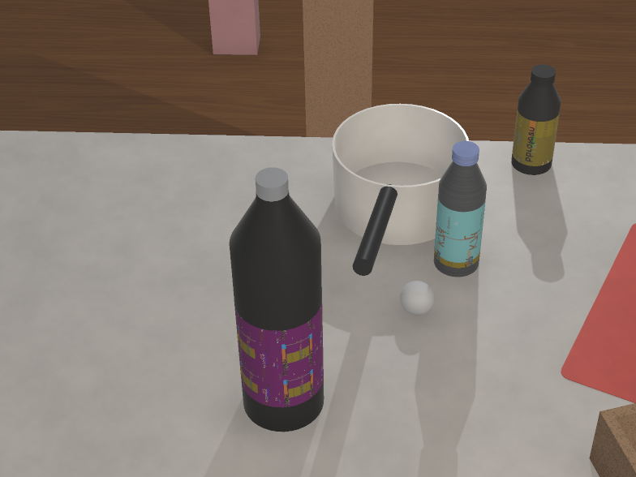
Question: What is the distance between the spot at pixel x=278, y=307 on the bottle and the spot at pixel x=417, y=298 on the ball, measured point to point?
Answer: 270 mm.

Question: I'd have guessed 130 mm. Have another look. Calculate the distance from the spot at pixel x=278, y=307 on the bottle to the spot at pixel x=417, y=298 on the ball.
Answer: 270 mm.

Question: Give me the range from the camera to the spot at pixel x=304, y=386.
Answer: 1225 mm.

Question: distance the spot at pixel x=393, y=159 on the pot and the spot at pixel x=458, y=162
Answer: 263 mm.

